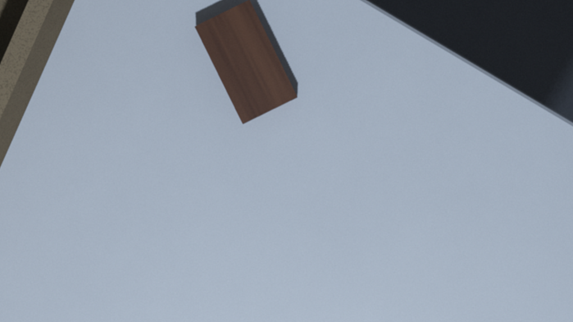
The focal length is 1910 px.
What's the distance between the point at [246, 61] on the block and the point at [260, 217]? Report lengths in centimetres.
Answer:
8.9
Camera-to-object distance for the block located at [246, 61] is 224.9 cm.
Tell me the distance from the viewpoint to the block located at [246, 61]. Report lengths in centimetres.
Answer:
224.9
